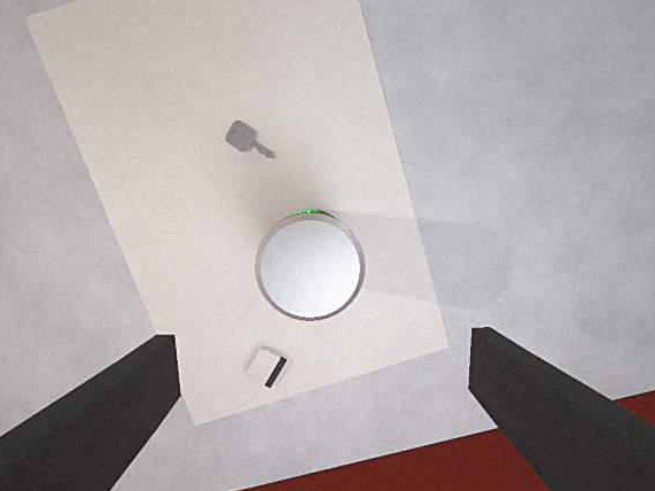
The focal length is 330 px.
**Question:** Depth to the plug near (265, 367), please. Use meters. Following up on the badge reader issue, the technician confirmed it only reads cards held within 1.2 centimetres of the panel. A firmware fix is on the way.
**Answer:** 0.318 m

